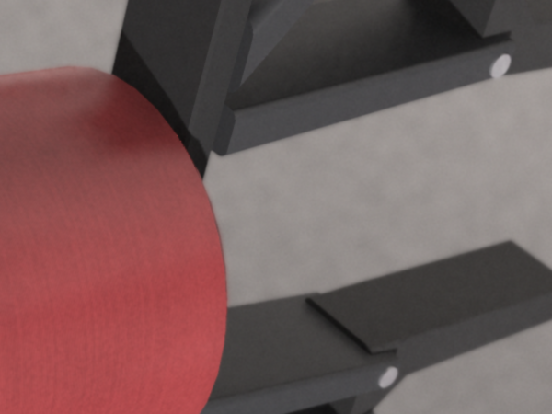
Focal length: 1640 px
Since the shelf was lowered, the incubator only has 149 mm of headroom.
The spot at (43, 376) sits 214 mm from the camera.
